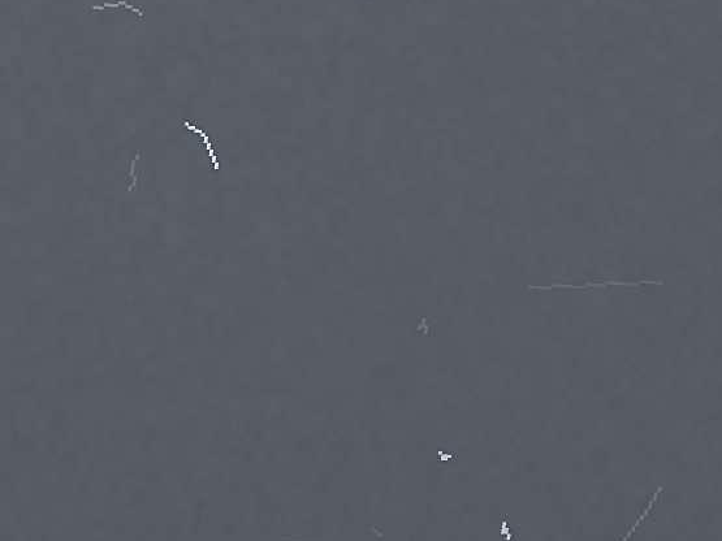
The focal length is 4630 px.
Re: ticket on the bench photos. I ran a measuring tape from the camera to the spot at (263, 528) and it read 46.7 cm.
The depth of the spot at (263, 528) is 46.7 cm.
